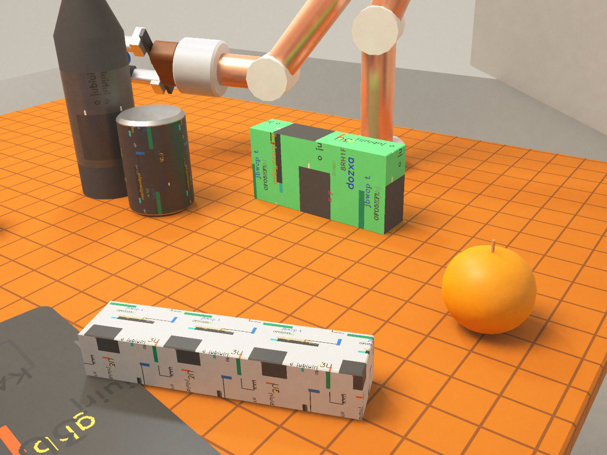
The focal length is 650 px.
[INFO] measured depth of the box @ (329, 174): 68 centimetres
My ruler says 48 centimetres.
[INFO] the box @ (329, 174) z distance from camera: 48 centimetres
